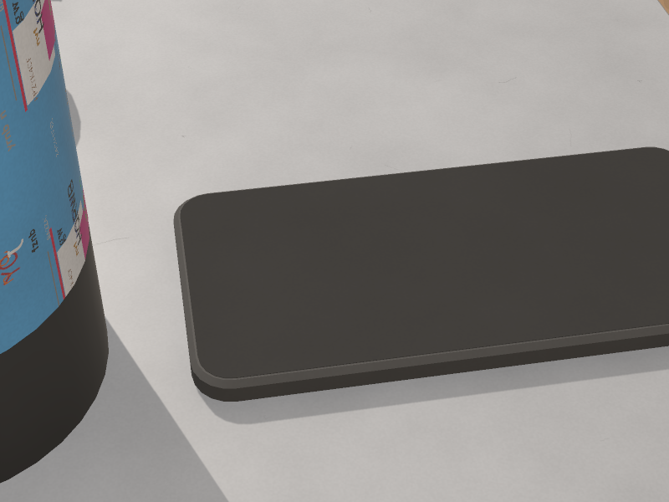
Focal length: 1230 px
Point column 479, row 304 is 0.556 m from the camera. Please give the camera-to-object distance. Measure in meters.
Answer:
0.556 m
